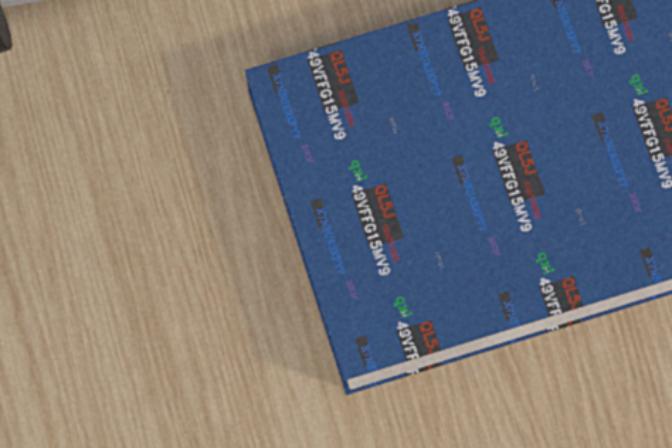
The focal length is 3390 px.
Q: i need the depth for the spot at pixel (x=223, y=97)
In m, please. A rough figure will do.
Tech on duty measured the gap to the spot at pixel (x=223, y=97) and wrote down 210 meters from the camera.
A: It looks closer to 1.3 meters, so I'd double-check that 210 meters.
